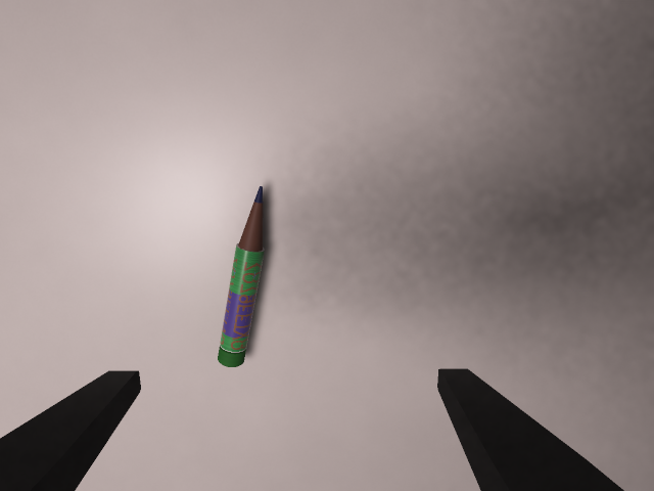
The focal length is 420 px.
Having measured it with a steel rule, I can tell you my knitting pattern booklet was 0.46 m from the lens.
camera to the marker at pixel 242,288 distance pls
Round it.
0.2 m

